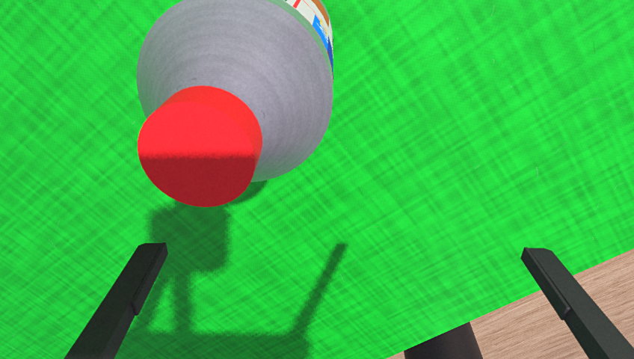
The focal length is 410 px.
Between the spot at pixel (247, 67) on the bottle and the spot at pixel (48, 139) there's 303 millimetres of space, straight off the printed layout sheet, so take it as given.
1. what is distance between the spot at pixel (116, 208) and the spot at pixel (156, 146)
307 millimetres
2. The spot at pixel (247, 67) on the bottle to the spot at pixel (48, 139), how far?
303 millimetres
